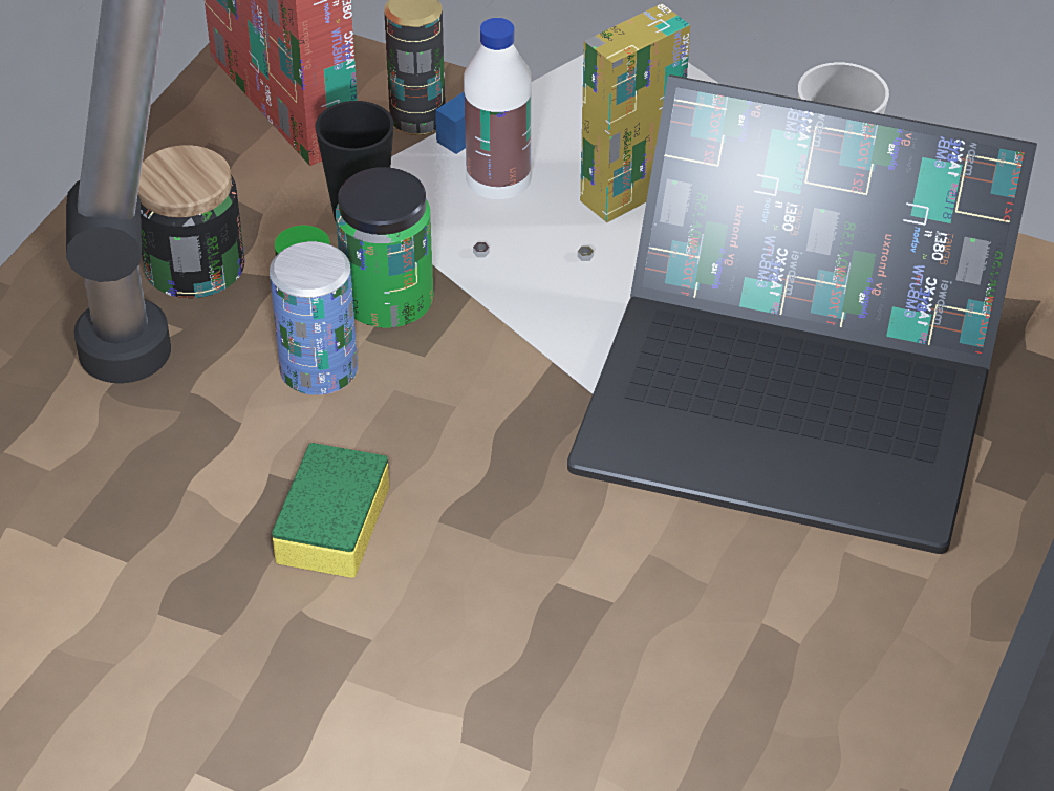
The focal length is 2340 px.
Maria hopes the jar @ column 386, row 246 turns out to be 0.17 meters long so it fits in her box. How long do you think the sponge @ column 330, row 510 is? The longest visible dimension of the sponge @ column 330, row 510 is 0.11 meters.
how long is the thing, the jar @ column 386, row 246 The span of the jar @ column 386, row 246 along its longest direction is 0.14 meters.
